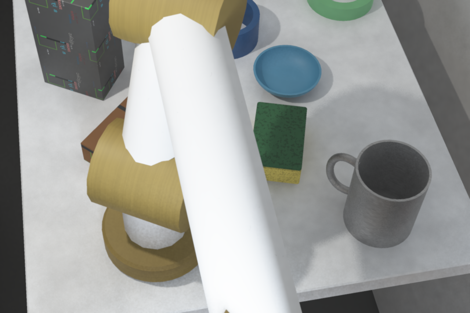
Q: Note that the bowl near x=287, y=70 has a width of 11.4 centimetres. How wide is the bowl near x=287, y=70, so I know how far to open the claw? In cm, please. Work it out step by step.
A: Actual size: about 11.4 cm (your figure)
So the width is 11.4 cm.
